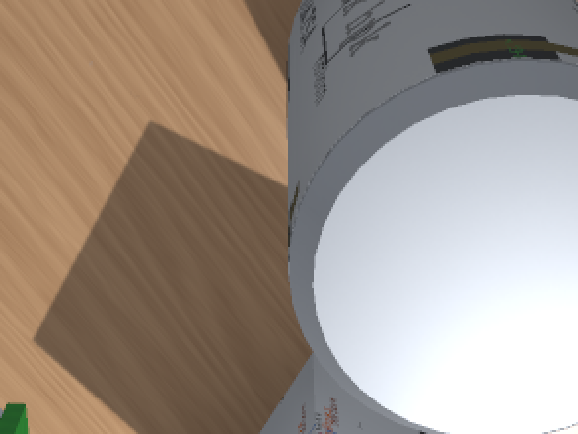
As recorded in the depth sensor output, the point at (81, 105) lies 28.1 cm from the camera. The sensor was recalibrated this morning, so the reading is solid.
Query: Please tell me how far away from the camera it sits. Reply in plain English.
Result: That's given as 28.1 cm.
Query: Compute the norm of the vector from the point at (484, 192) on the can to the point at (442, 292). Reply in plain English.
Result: 2 cm
